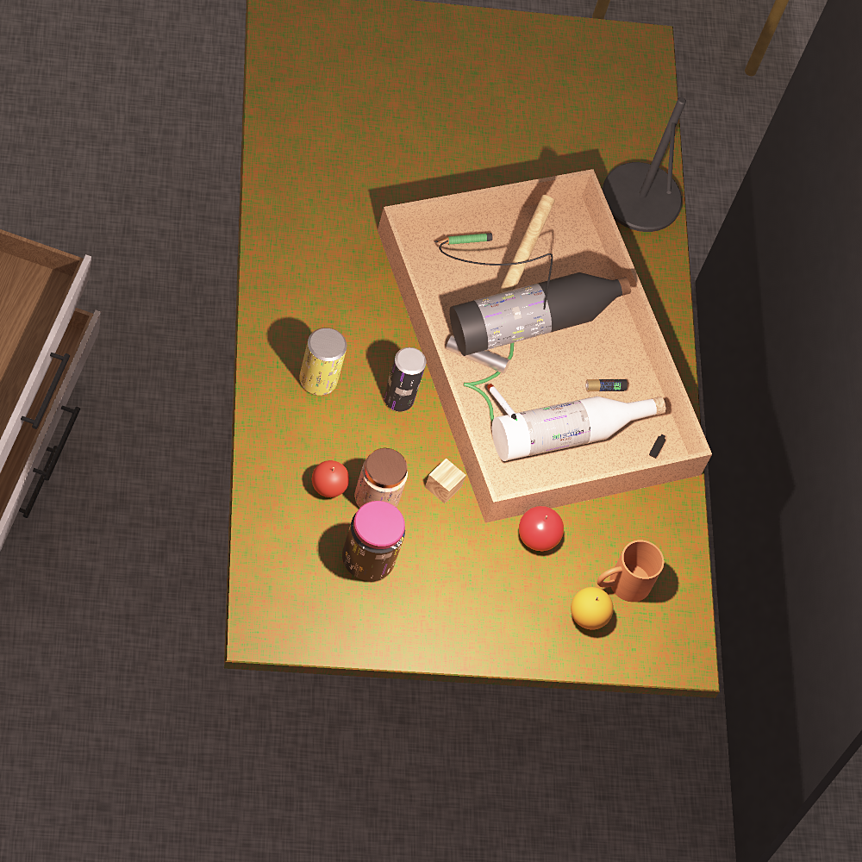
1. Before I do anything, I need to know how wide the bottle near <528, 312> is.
~9 cm.
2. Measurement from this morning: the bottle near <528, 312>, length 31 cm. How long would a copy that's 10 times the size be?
310 cm.
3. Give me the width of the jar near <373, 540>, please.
~8 cm.
